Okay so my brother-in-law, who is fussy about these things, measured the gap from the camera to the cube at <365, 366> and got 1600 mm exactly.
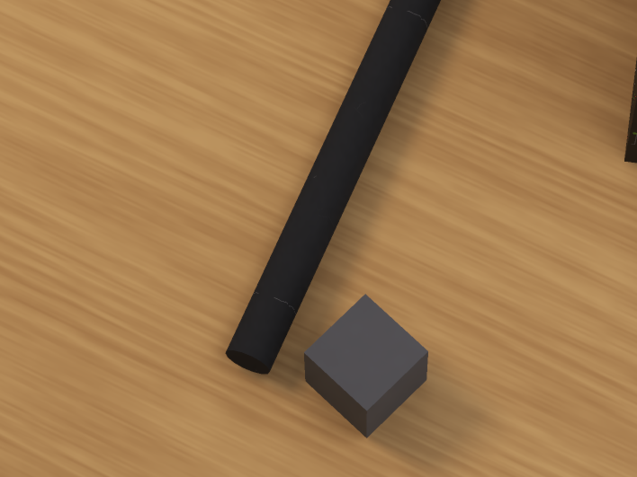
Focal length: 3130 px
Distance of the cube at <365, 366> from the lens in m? 1.6 m
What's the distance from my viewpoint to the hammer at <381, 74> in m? 1.68 m
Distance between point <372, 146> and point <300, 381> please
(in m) 0.13 m
